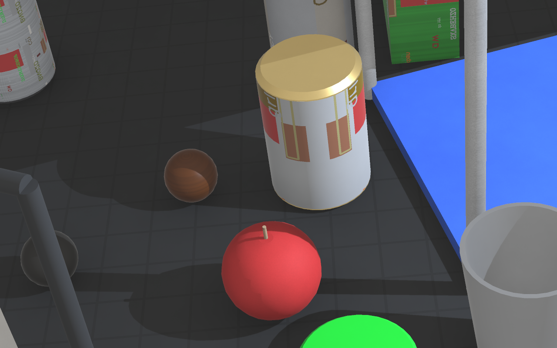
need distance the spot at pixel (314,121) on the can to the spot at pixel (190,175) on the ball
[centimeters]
about 11.1 centimeters
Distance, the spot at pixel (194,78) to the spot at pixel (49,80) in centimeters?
about 12.5 centimeters
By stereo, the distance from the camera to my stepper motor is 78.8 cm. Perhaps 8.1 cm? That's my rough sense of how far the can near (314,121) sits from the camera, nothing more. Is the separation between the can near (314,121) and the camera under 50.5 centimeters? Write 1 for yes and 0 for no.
0
